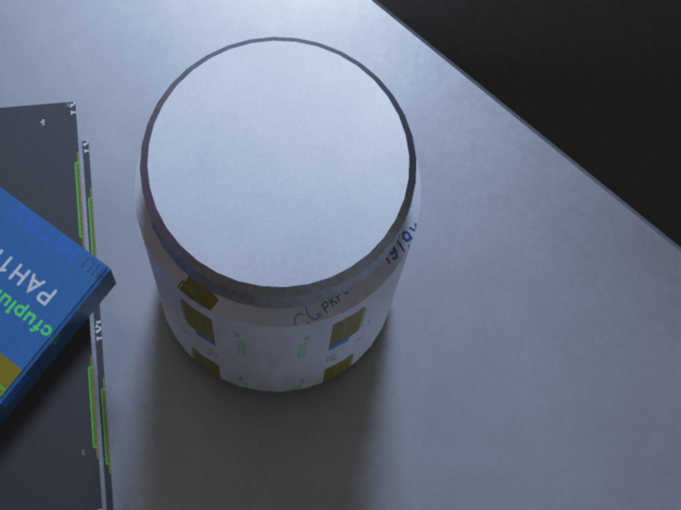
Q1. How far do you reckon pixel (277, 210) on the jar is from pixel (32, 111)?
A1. 11.9 cm

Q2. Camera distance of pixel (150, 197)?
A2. 34.6 cm

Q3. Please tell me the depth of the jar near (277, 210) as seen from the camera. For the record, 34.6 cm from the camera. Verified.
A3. 34.6 cm

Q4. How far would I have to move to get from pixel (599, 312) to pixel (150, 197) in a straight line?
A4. 17.2 cm

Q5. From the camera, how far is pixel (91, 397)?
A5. 40.8 cm

